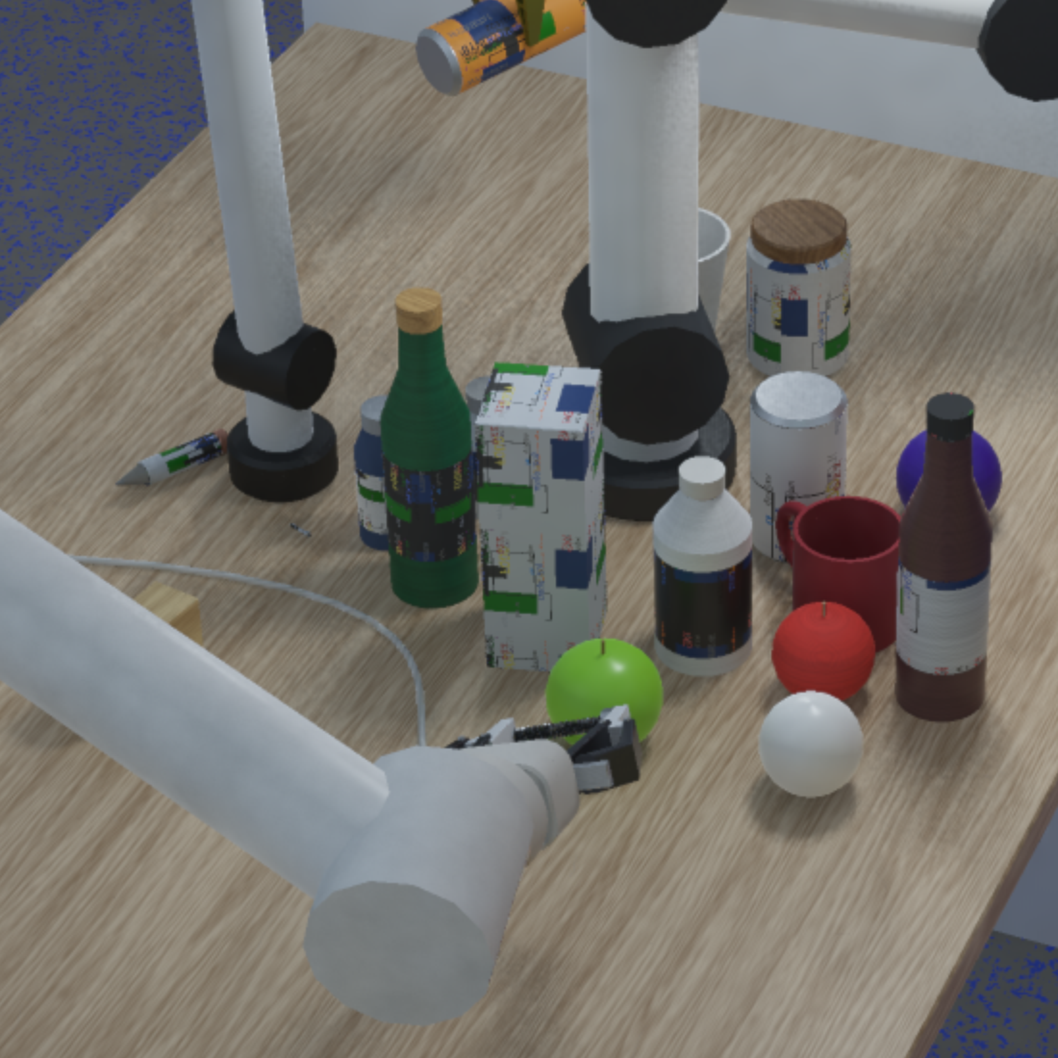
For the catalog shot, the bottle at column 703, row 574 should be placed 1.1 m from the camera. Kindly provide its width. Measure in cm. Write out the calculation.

Distance ≈ 252.5 cm
Opposite edges: (654, 566), (751, 566)
Span in the image = 751 - 654 = 97 px
Focal length ≈ 3860 px
Actual span = distance × span in the image / focal length = 252.5 × 97 / 3860 = 6.3 cm
